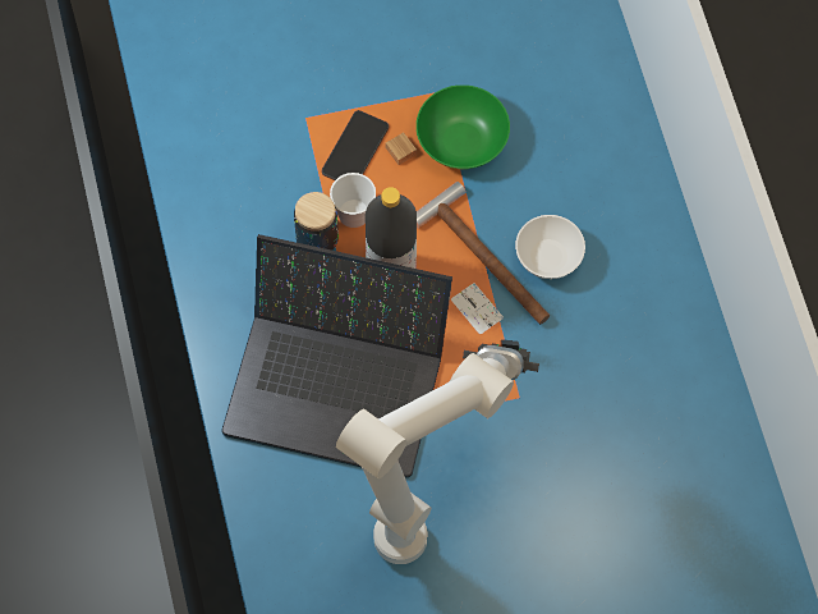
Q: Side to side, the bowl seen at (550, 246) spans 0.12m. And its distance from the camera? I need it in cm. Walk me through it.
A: Physical span = 12.0 cm (from the question)
Endpoints: (527, 223), (573, 269)
Apparent span = √((573 - 527)² + (269 - 223)²) = 65 px
Focal length ≈ 2160 px
Depth = focal length × physical span / apparent span = 2160 × 12.0 / 65 = 398.8 cm
